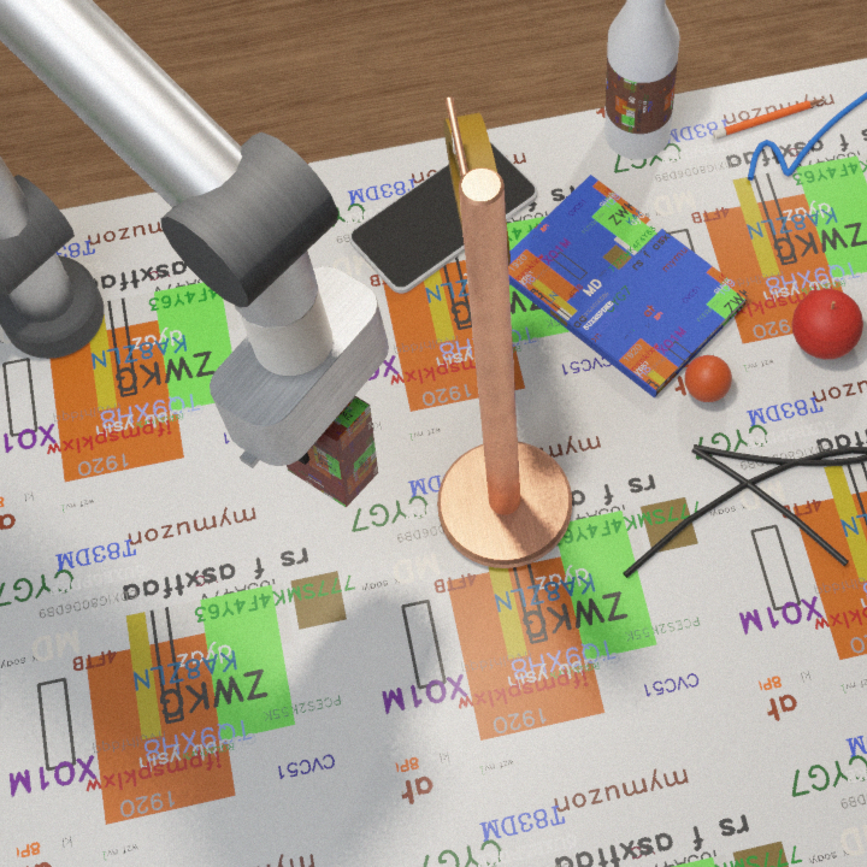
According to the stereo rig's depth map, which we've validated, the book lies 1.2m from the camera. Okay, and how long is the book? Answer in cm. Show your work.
Distance ≈ 120.0 cm (given)
Endpoints: (543, 220), (702, 347)
Size in the image = √((702 − 543)² + (347 − 220)²) = 203 px
Focal length ≈ 1770 px
Real size = distance × size in the image ÷ focal length = 120.0 × 203 ÷ 1770 = 13.8 cm
